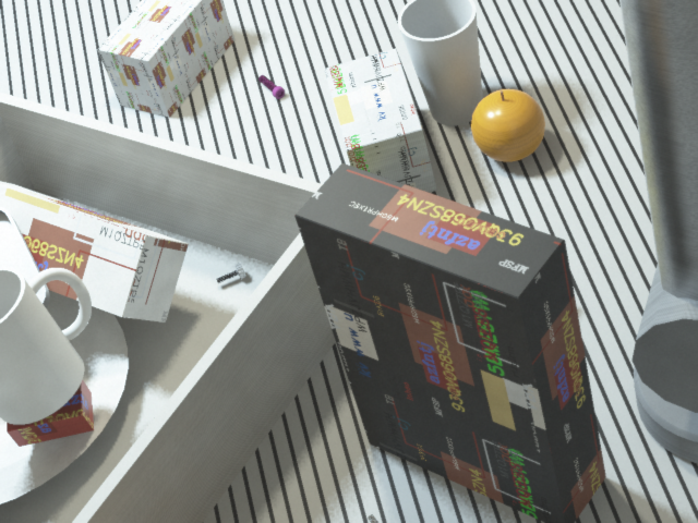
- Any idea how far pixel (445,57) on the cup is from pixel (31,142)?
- approx 39.9 cm
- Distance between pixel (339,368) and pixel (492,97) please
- Roughly 29.3 cm in a straight line.
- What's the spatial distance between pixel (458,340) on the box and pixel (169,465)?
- Looks like 26.3 cm.
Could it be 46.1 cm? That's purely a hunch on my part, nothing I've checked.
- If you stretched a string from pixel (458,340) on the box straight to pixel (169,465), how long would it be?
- That's roughly 26.3 cm.
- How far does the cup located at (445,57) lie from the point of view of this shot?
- Approximately 156.4 cm.
